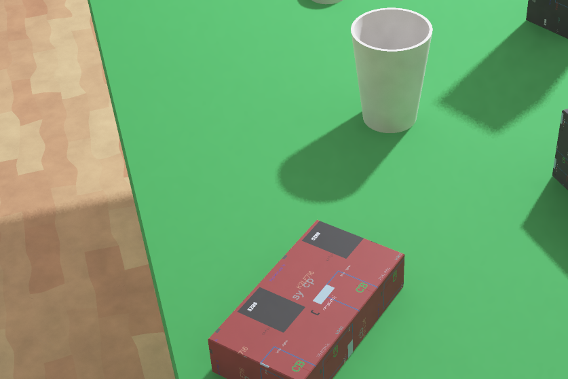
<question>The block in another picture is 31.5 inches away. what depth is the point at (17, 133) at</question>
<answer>86.6 inches.</answer>
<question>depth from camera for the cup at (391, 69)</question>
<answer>40.4 inches.</answer>
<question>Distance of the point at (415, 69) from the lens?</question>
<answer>40.8 inches.</answer>
